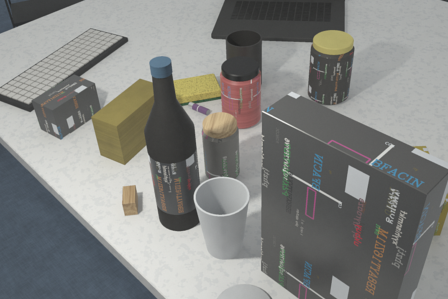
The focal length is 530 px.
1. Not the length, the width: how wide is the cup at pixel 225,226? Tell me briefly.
0.072 metres
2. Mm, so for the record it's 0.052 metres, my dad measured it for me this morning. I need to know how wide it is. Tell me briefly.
0.052 metres wide.
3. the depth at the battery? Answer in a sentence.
It's 0.816 metres away.
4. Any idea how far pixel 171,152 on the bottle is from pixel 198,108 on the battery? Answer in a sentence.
I get 0.266 metres.
